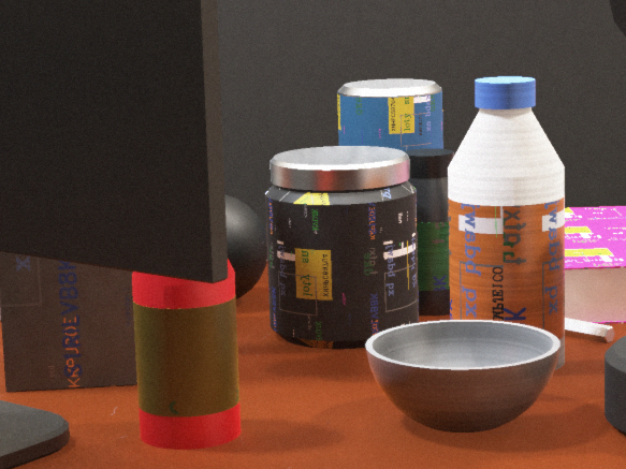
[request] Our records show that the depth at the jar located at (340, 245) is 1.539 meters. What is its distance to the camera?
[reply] 1.539 meters
